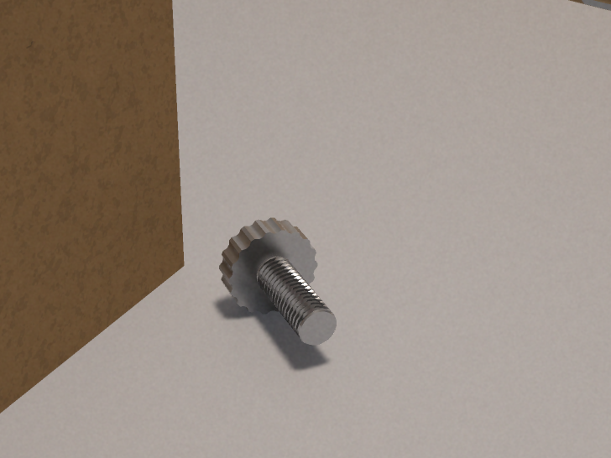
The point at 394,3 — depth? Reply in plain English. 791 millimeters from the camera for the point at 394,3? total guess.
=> I'd estimate 520 millimeters.
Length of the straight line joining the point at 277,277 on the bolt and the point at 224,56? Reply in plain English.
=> My estimate is 185 millimeters.
